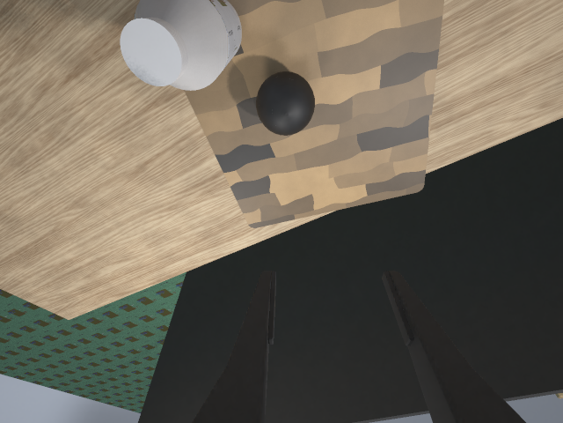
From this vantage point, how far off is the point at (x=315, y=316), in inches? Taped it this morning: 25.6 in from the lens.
25.6 in.
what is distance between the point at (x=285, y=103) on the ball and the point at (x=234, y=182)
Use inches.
6.6 in.
